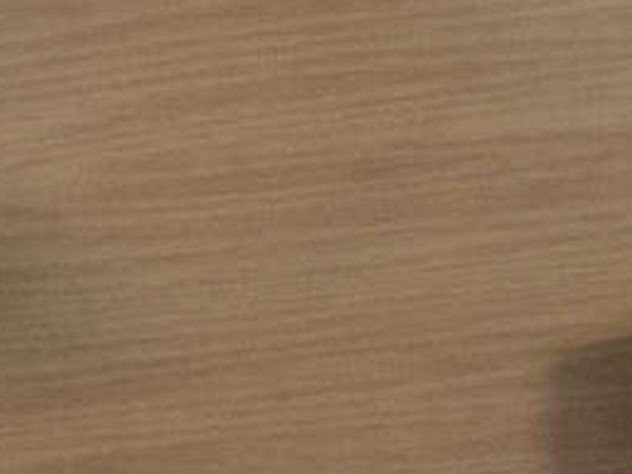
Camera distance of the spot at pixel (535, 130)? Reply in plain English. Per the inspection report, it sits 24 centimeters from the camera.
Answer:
In camera coordinates, the spot at pixel (535, 130) has a depth of 24 centimeters.
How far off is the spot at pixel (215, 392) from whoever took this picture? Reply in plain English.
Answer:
The camera is separated from the spot at pixel (215, 392) by 26.8 centimeters.
